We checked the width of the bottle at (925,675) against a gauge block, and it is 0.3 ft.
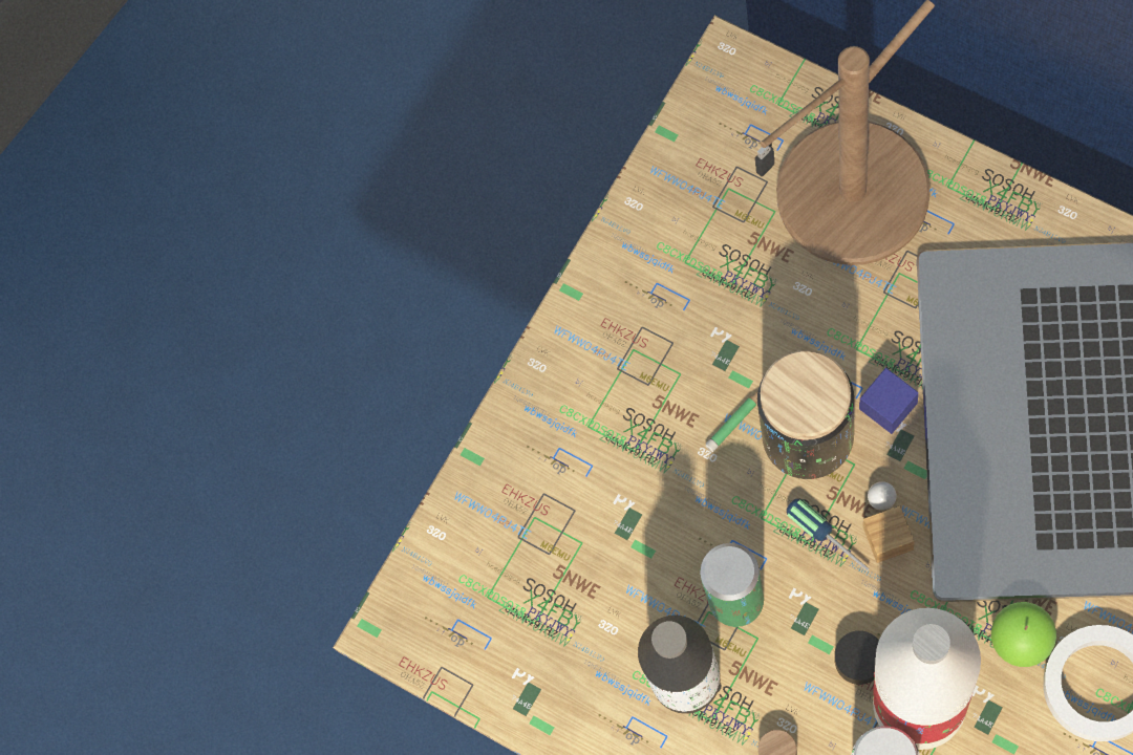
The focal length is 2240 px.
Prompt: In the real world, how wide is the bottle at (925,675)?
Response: Edge to edge, the bottle at (925,675) spans 0.3 ft.

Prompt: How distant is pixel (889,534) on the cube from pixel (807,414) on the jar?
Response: Measured in 3D, the distance from pixel (807,414) on the jar to pixel (889,534) on the cube is 0.6 ft.

